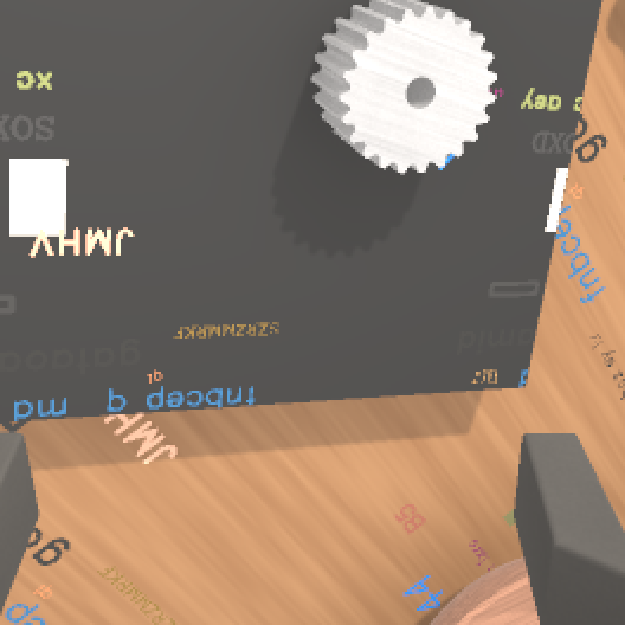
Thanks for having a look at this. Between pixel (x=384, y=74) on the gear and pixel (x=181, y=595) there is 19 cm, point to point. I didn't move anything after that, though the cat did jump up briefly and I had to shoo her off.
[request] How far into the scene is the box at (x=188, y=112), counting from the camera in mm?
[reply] around 220 millimeters
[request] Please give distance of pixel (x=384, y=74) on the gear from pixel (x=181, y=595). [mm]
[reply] 190 millimeters
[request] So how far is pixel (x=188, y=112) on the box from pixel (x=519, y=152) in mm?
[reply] around 95 millimeters
